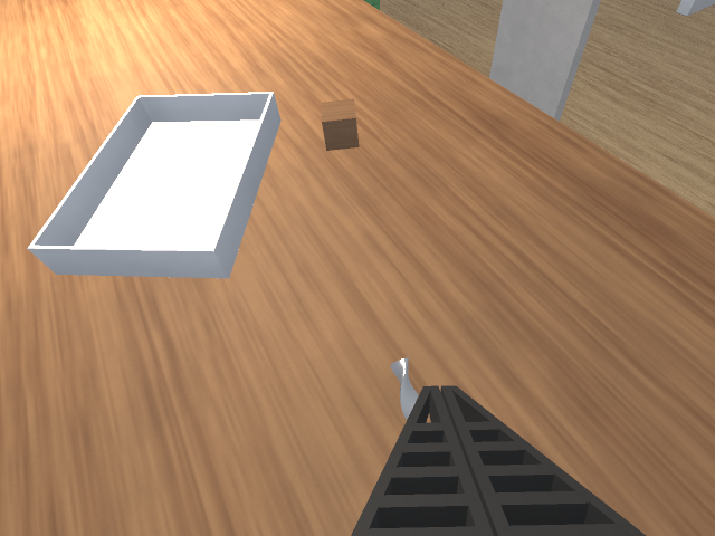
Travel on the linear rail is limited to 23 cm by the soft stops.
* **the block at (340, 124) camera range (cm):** 31
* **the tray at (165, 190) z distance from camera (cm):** 31
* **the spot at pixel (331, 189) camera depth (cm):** 30.1
